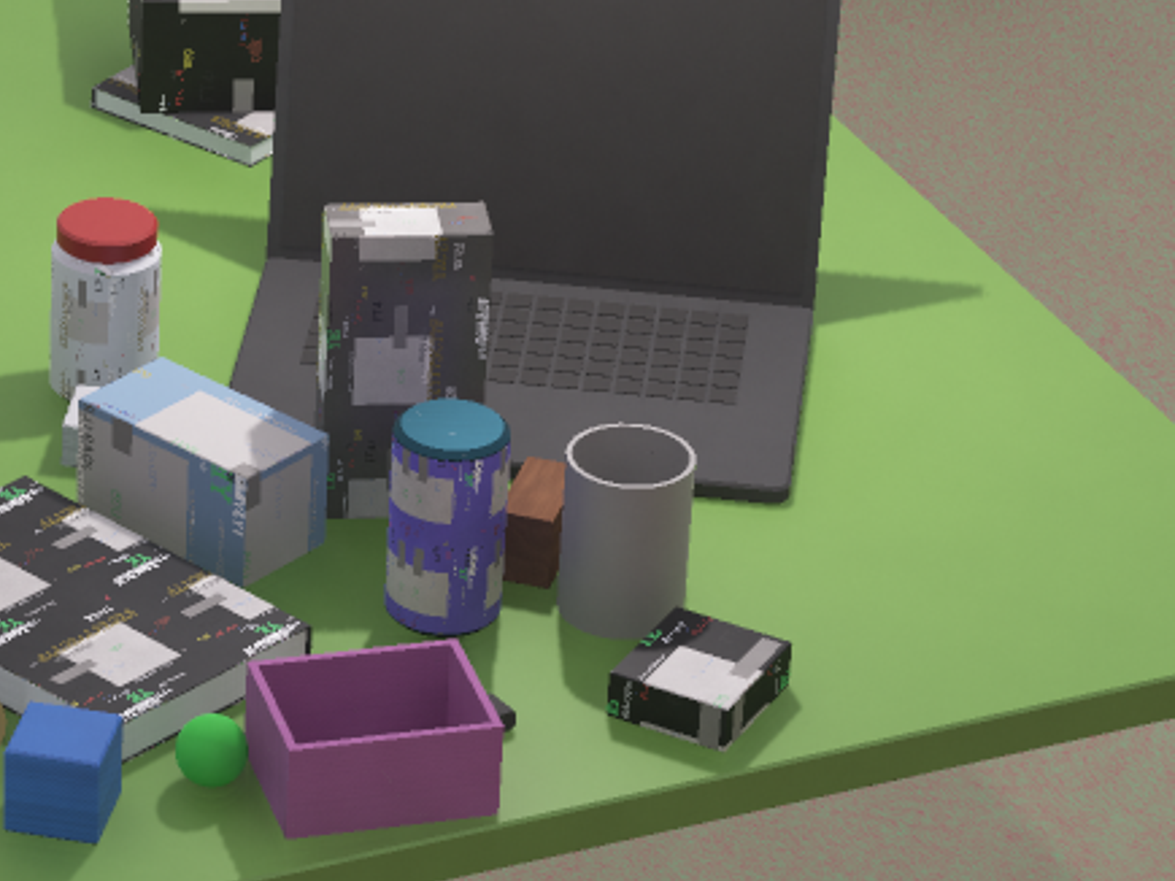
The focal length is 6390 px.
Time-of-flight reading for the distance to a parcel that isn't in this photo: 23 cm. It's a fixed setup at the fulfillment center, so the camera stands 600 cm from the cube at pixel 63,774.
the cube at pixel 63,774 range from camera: 600 cm
